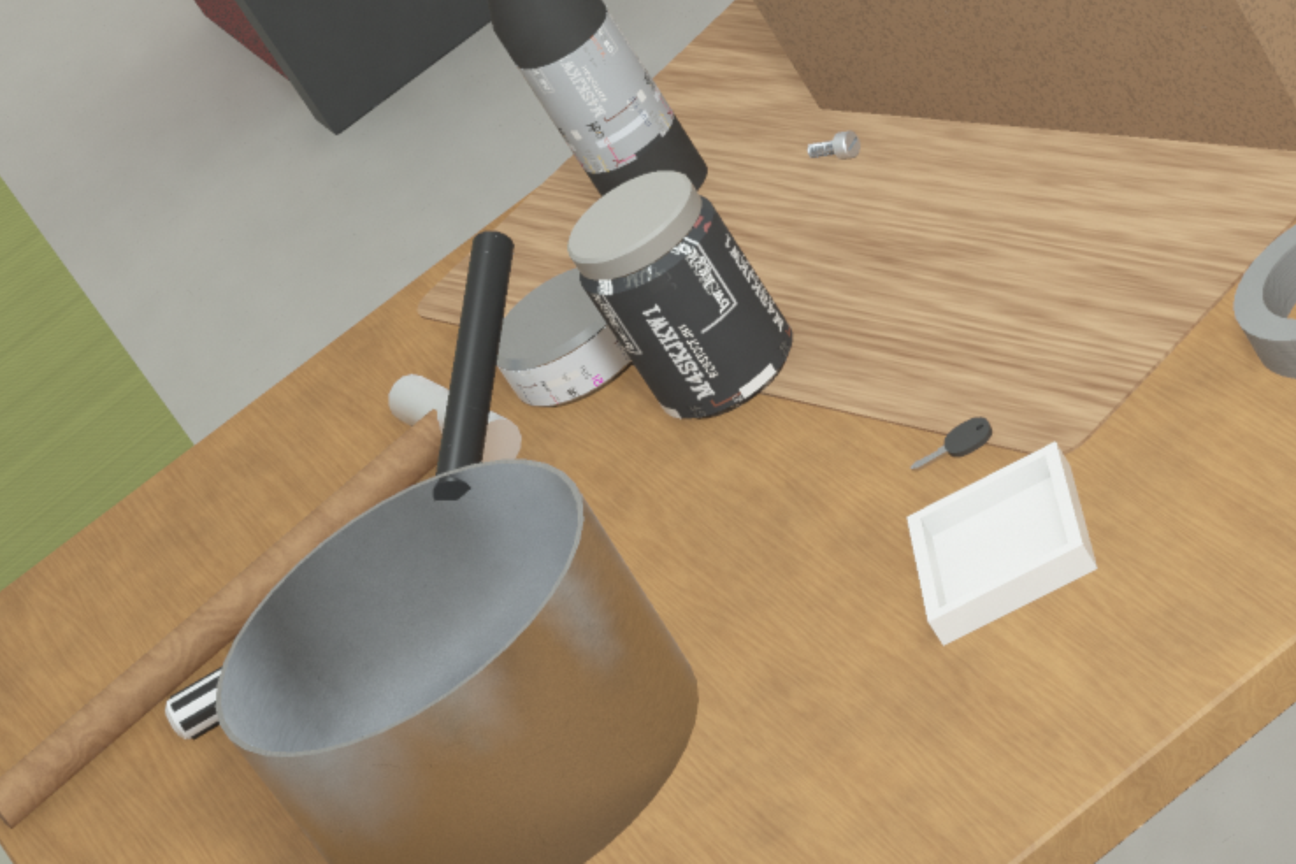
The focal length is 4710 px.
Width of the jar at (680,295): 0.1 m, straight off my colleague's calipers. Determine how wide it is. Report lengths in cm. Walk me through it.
True size: about 10.0 cm (your figure)
So the width is 10.0 cm.
